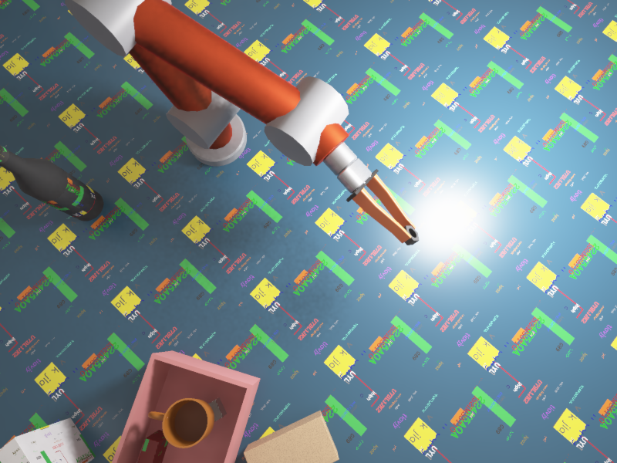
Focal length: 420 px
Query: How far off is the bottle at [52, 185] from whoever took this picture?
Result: Approx. 0.802 meters
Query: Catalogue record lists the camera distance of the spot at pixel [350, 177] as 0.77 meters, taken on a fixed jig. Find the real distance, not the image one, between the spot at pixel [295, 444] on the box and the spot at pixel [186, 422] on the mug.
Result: Approx. 0.228 meters
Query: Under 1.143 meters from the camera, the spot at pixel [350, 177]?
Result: Yes
